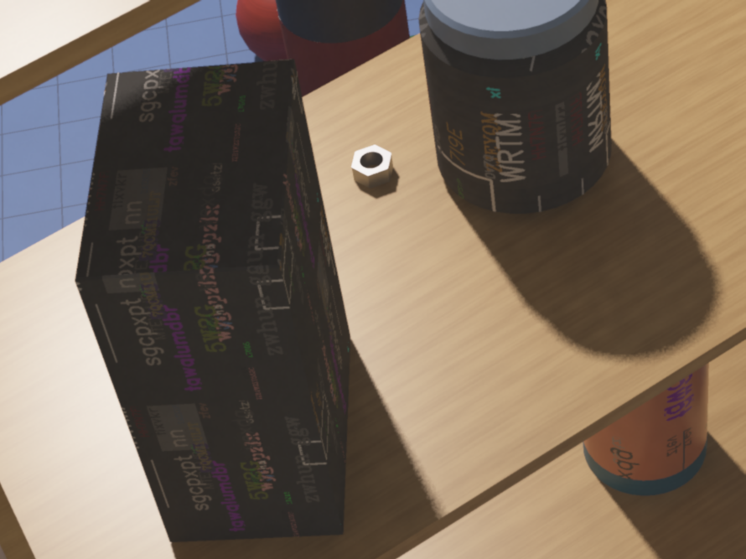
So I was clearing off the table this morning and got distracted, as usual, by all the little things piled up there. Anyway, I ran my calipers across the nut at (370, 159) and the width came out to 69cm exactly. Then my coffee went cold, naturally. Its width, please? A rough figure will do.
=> That 69cm doesn't fit this picture. I'd estimate 2cm.
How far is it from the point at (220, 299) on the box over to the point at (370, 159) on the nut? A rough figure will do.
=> 24cm
